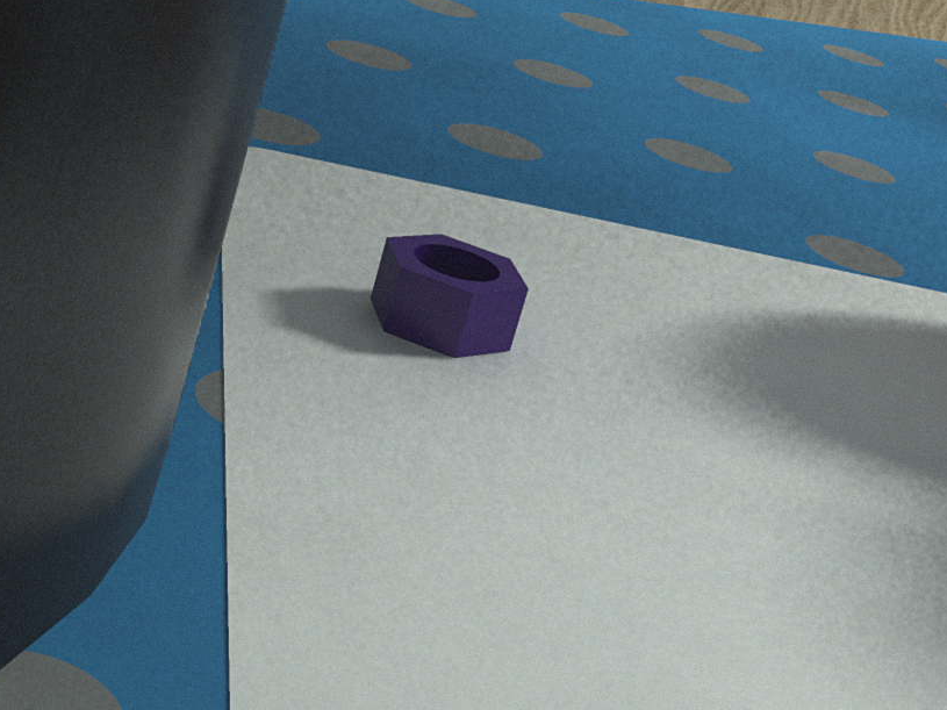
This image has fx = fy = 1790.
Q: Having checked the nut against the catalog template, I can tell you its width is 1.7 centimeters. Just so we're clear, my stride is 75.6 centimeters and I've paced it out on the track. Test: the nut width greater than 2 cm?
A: no
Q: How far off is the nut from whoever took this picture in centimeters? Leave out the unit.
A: 19.9
